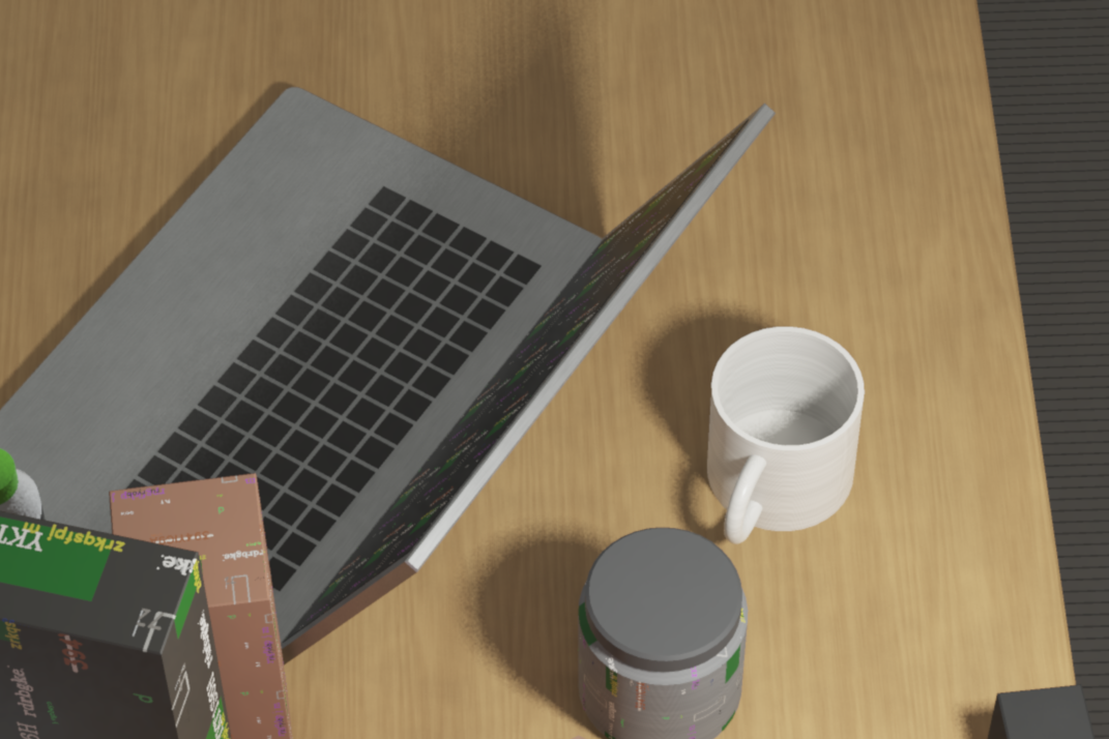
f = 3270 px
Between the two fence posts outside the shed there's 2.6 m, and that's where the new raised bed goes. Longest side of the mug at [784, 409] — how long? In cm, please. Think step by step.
Distance ≈ 179.3 cm
Endpoints: (779, 530), (791, 327)
Size in pixels = √((791 - 779)² + (530 - 327)²) = 203 px
Real size = distance · size in pixels / focal length = 179.3 · 203 / 3270 = 11.1 cm
